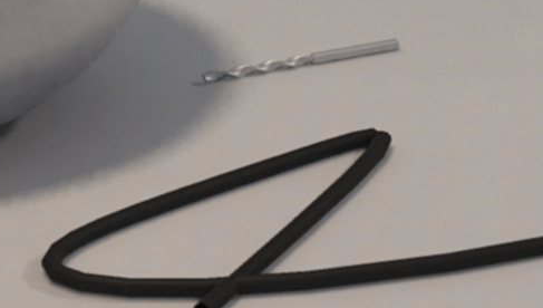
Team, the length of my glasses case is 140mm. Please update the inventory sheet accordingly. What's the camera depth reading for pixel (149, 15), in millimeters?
approximately 1145mm

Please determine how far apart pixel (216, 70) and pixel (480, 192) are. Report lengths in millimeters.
approximately 120mm

